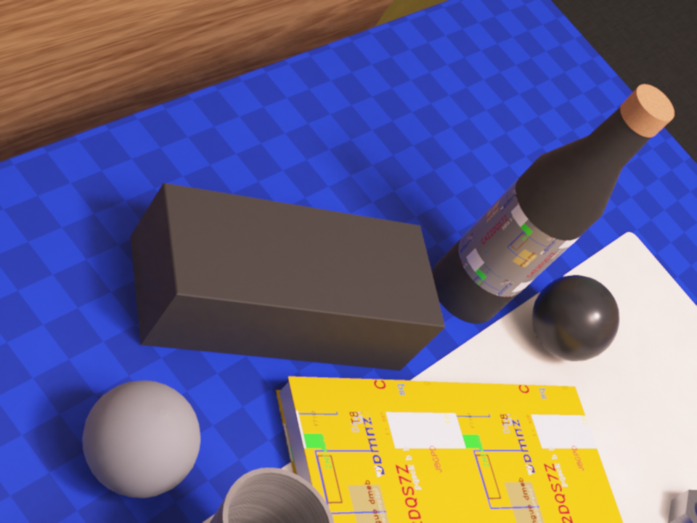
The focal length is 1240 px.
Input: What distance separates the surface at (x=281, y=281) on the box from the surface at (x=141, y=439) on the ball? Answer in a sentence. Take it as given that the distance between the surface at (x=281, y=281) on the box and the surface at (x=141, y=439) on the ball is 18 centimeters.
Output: The segment joining the surface at (x=281, y=281) on the box and the surface at (x=141, y=439) on the ball has a length of 18 centimeters.
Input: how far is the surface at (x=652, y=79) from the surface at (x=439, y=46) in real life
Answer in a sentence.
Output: A string stretched from the surface at (x=439, y=46) to the surface at (x=652, y=79) would measure 169.1 centimeters.
